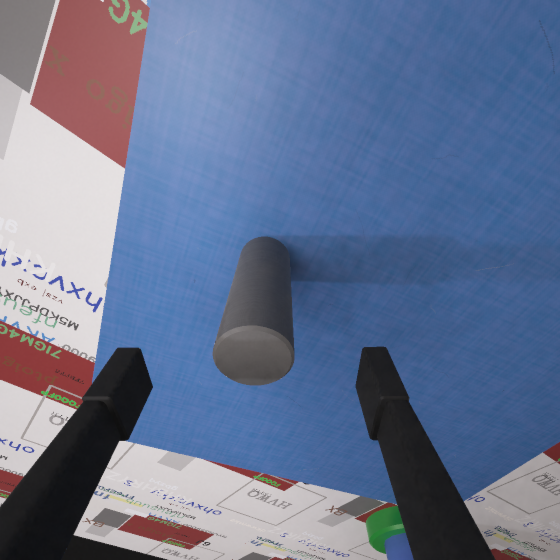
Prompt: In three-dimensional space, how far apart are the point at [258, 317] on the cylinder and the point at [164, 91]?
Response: 11.6 cm

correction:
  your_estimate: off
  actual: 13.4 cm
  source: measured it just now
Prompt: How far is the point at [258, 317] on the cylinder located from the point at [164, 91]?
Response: 13.4 cm

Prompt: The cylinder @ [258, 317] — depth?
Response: 12.1 cm

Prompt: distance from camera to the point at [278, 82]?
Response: 15.4 cm

